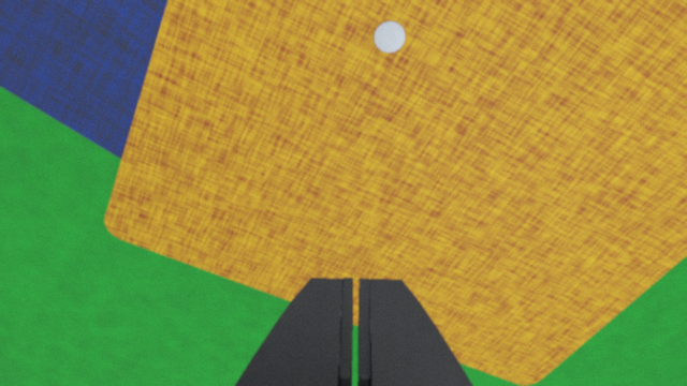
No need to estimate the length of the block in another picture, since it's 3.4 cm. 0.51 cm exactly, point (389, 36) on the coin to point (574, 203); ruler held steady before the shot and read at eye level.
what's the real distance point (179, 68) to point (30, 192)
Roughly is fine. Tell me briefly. Close to 116 cm.
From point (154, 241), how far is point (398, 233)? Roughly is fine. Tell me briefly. 21 cm
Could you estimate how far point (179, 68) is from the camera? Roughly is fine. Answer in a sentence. Its depth is about 34 cm.
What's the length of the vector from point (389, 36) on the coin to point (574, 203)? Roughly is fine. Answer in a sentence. About 20 cm, going by the photo. Is 0.51 cm a typo?
